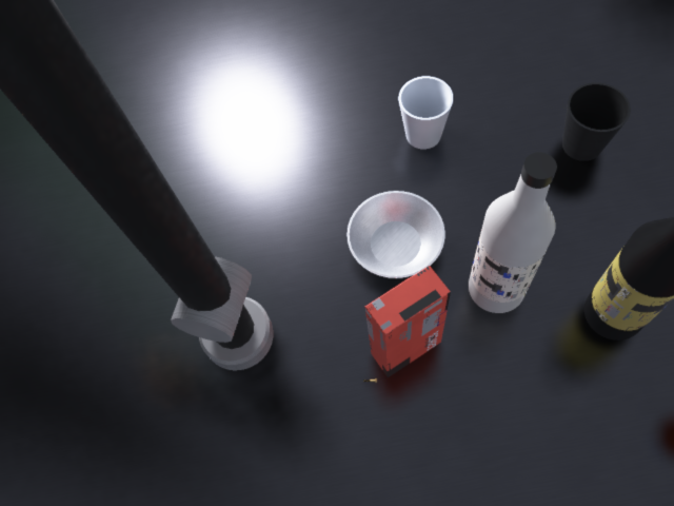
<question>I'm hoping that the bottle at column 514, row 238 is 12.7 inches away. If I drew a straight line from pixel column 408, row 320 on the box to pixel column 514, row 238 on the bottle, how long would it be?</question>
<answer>5.6 inches</answer>
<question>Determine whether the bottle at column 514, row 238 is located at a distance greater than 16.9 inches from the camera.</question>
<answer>yes</answer>
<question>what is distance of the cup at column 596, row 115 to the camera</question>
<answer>37.2 inches</answer>
